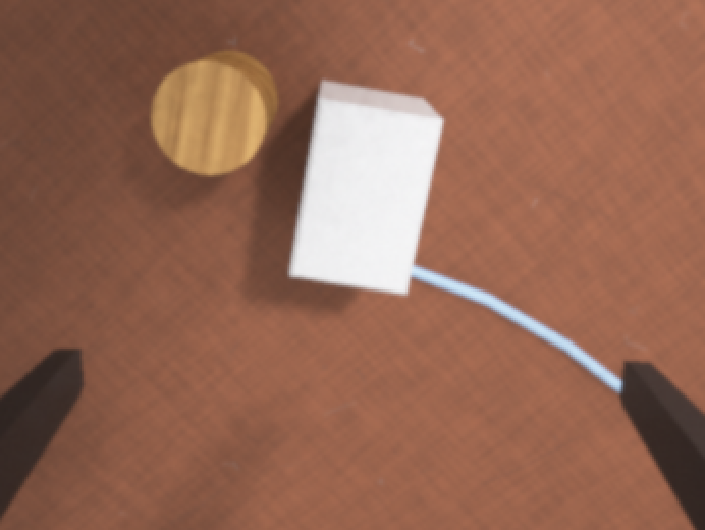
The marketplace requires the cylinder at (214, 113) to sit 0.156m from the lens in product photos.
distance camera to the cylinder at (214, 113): 0.212m
